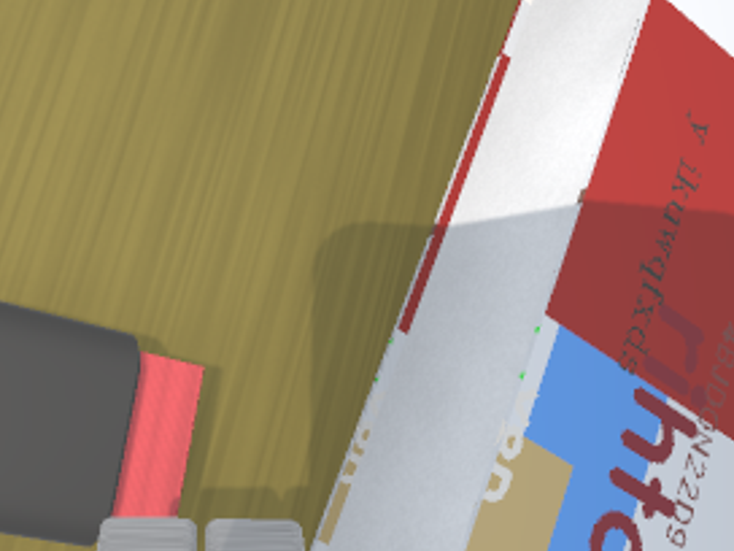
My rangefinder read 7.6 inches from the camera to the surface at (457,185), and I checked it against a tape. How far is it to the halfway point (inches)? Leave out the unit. 3.8
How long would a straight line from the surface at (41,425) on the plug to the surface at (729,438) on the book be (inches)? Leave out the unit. 4.1
